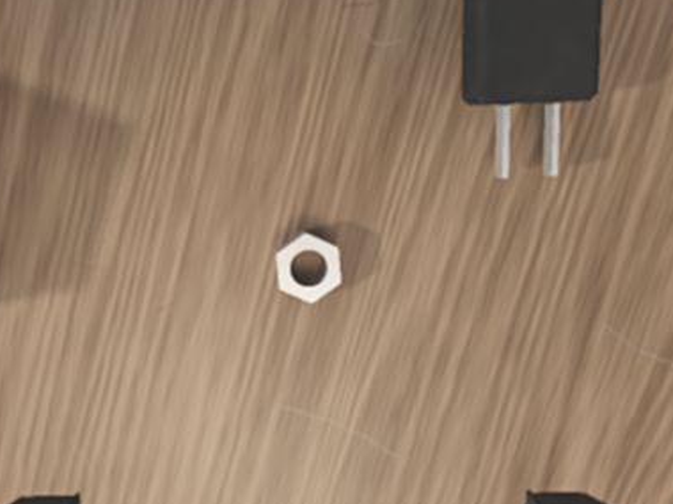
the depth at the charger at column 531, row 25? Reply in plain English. The depth is 21.8 cm.
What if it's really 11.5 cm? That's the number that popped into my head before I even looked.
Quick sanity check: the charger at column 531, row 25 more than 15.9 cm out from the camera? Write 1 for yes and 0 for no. 1
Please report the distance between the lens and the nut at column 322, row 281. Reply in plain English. It's about 23.2 cm away.
